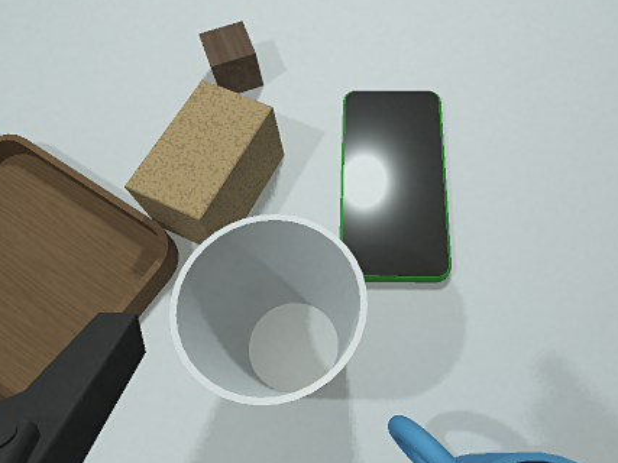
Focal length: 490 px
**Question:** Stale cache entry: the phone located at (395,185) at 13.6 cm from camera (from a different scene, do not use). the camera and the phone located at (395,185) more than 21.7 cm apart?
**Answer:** yes

